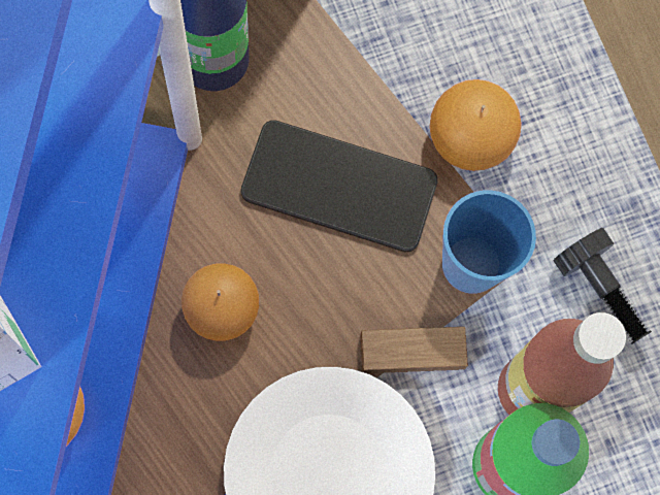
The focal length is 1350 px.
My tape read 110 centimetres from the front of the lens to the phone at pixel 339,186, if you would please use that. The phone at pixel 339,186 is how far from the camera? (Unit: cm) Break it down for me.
Distance from the camera = 110.0 cm (from the question)
Answer: 110.0 cm
